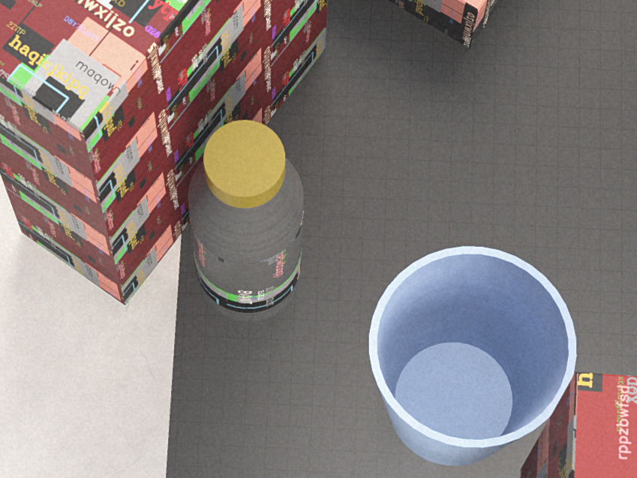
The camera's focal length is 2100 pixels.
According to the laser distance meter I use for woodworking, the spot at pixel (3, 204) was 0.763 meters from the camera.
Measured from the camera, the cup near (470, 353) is 0.746 meters away.
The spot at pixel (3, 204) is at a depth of 0.763 meters.
